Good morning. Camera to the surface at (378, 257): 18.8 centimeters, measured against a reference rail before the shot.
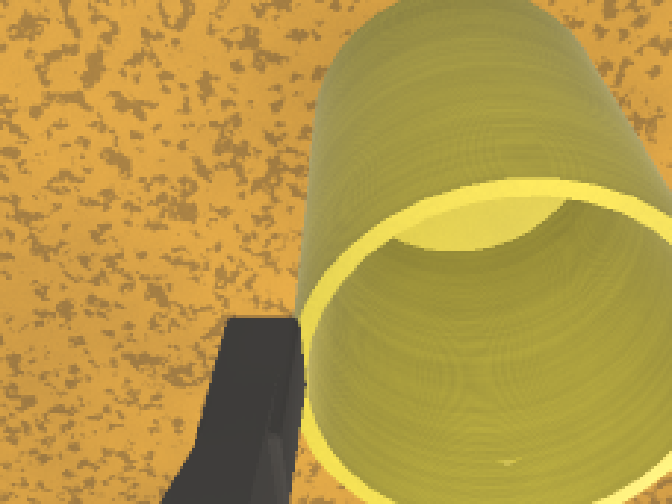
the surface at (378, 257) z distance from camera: 18.8 centimeters
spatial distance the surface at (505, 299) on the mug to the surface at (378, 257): 2.7 centimeters
